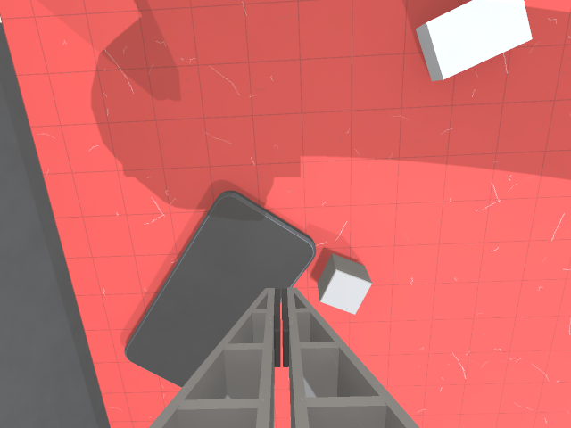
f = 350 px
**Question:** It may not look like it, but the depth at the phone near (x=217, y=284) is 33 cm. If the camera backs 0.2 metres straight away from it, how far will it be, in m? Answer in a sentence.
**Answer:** Going by the figure you gave, it's 0.53 metres.

